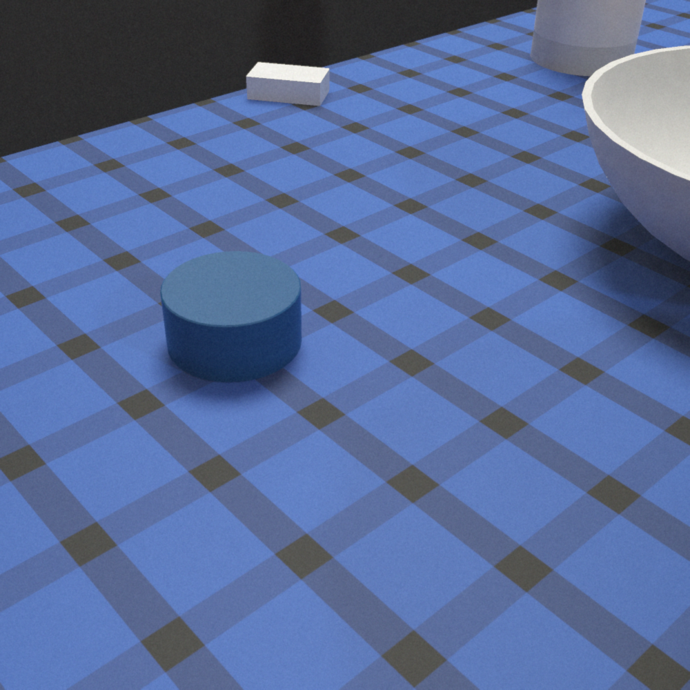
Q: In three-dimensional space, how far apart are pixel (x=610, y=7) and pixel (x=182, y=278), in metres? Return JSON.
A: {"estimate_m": 0.3}
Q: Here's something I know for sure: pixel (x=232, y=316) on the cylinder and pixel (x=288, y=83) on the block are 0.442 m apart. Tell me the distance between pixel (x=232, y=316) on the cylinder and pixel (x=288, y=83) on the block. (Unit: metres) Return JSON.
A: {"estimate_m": 0.442}
